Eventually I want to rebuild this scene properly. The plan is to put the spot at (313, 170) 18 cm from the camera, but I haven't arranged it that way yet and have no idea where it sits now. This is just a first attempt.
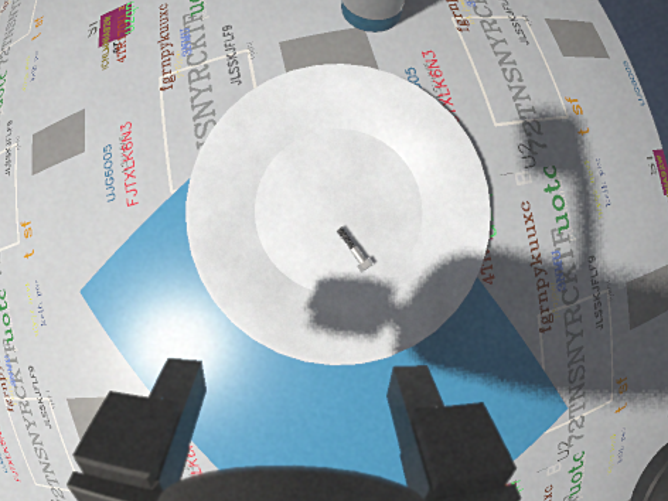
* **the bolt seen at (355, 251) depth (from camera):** 20.5 cm
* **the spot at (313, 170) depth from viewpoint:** 21.3 cm
